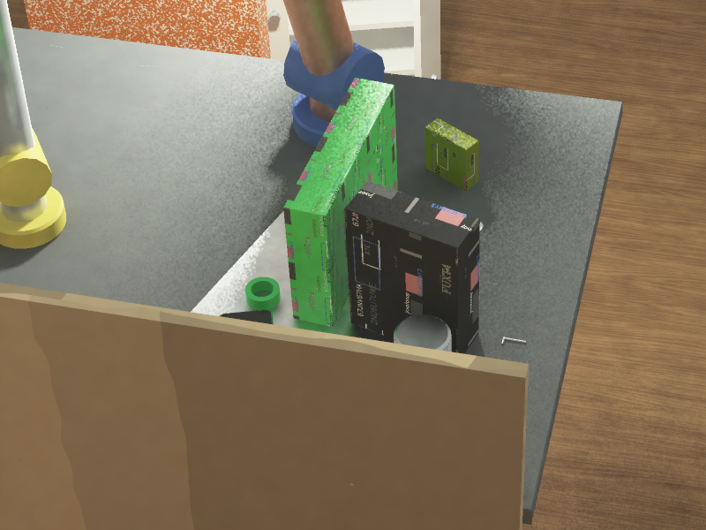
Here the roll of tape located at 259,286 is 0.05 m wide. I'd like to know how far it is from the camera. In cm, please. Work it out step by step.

True size ≈ 5.0 cm (given)
Opposite edges: (245, 293), (279, 293)
Size in the image = 279 - 245 = 34 px
Focal length ≈ 1800 px
Depth = focal length × true size / size in the image = 1800 × 5.0 / 34 = 264.7 cm
